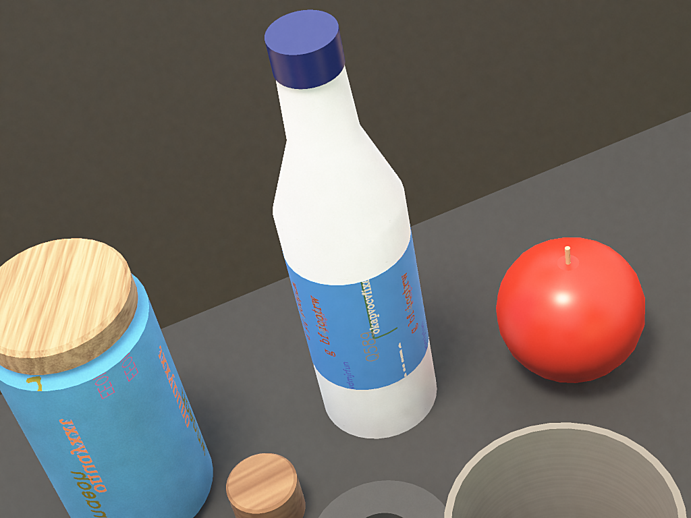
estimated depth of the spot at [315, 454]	26 inches
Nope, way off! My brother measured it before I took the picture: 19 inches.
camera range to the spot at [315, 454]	19 inches
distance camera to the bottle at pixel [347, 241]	16 inches
